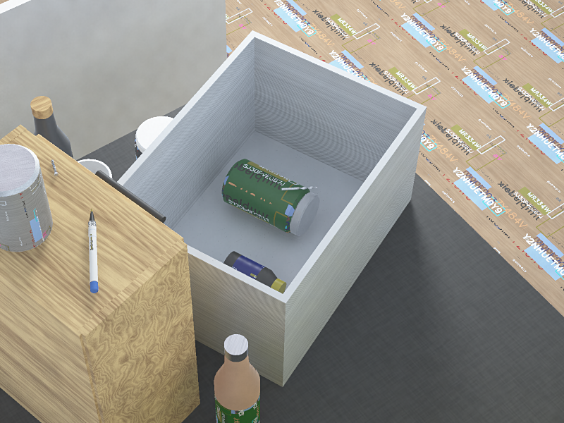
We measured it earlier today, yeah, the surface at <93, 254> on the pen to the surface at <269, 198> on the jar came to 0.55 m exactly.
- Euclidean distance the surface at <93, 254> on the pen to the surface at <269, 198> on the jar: 0.55 m.
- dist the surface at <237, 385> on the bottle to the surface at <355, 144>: 0.56 m.
